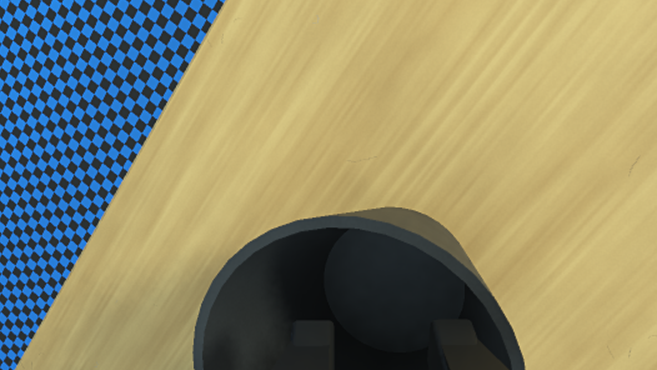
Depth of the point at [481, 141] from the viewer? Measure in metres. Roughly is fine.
Around 0.19 meters.
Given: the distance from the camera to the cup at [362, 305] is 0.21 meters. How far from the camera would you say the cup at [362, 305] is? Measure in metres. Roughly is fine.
0.21 meters.
